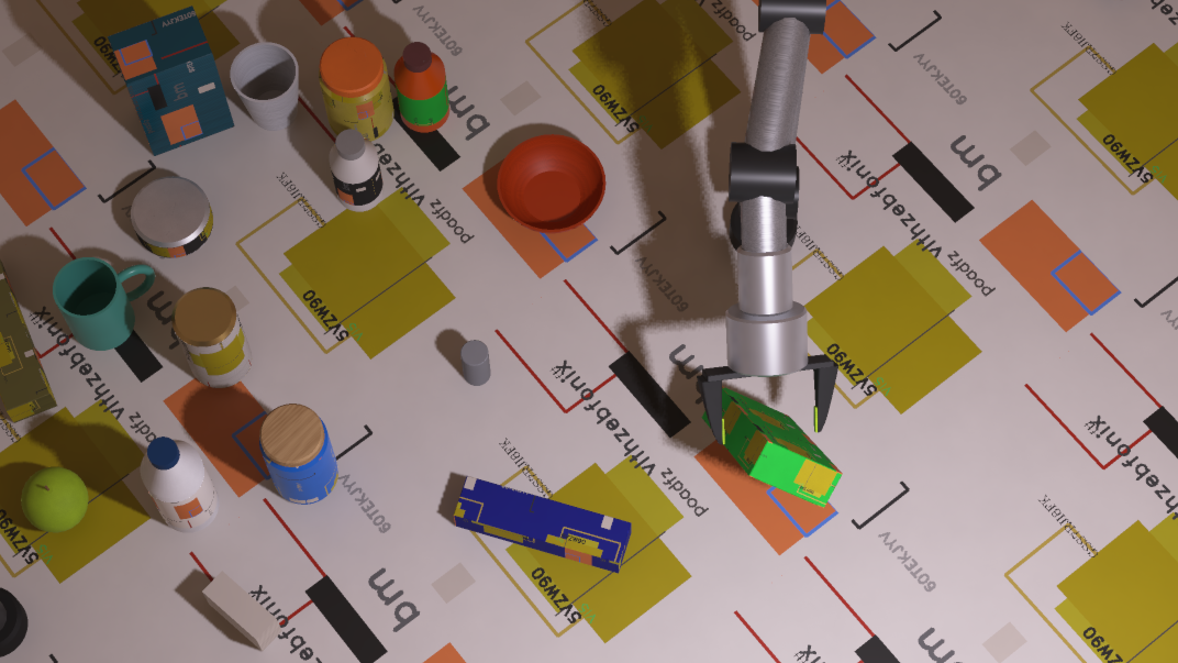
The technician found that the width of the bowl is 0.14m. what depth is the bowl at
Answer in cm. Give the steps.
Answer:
Real size ≈ 14.0 cm, as given
Opposite edges: (515, 219), (587, 147)
Size in pixels = √((587 − 515)² + (219 − 147)²) = 102 px
Focal length ≈ 2320 px
Depth = focal length × real size / size in pixels = 2320 × 14.0 / 102 = 318.4 cm
